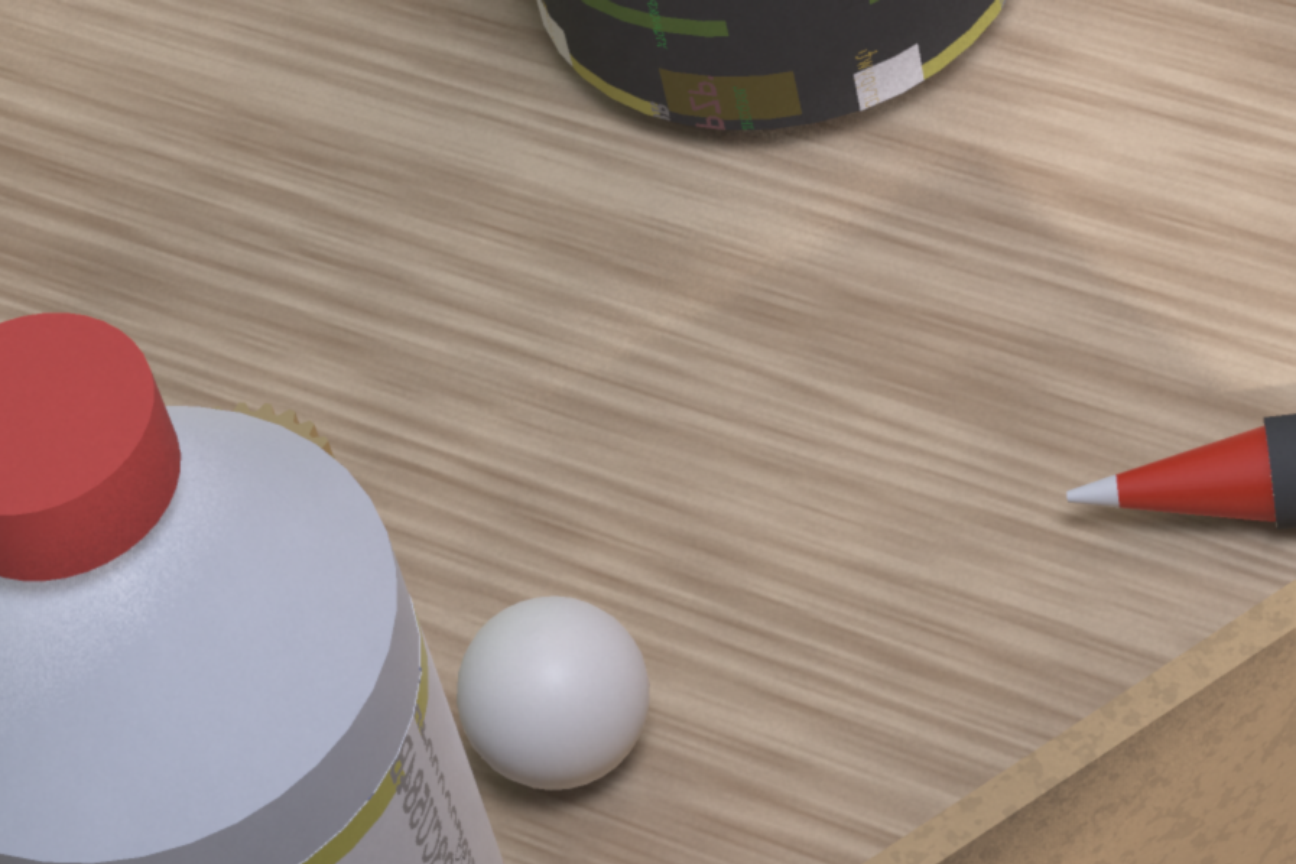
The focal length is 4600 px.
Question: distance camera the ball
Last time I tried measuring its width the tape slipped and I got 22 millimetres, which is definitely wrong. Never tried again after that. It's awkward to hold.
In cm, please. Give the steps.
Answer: True span ≈ 2.7 cm
Edge pixels: (471, 644), (635, 742)
Span in the image = √((635 − 471)² + (742 − 644)²) = 191 px
Distance = focal length × true span ÷ span in the image = 4600 × 2.7 ÷ 191 = 65.0 cm
